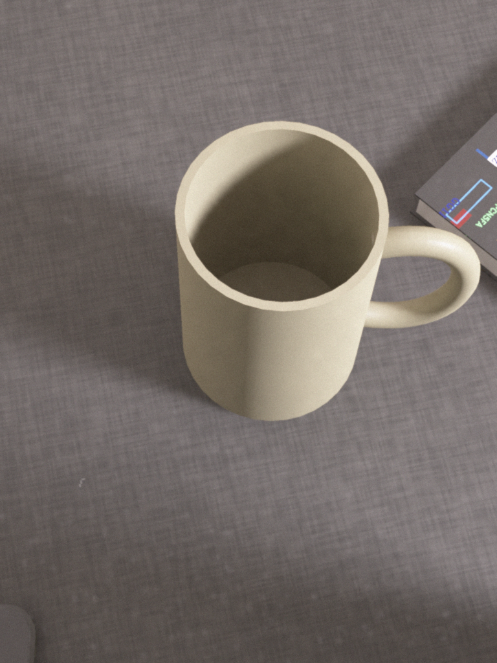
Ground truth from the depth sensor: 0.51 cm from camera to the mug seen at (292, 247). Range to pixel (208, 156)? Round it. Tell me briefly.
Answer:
About 0.43 m.
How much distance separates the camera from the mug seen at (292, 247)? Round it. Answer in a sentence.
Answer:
It looks closer to 0.51 m, so I'd double-check that 0.51 cm.
